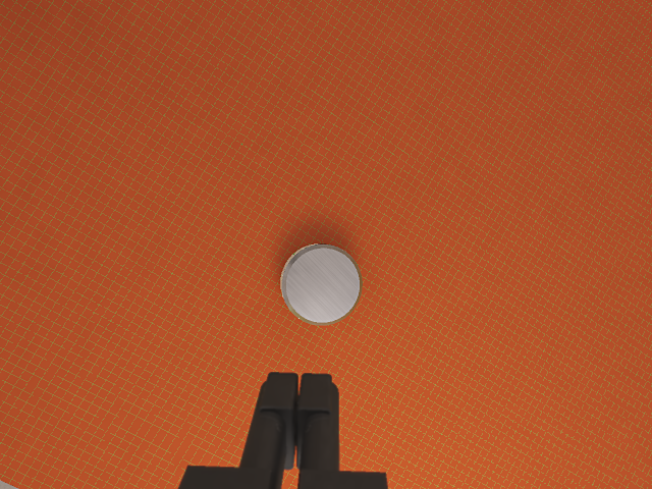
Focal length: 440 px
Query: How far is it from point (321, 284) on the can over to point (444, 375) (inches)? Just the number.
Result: 7.5
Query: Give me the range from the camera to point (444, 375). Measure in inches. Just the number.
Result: 20
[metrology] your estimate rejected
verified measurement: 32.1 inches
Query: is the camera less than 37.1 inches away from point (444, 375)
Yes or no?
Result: Yes
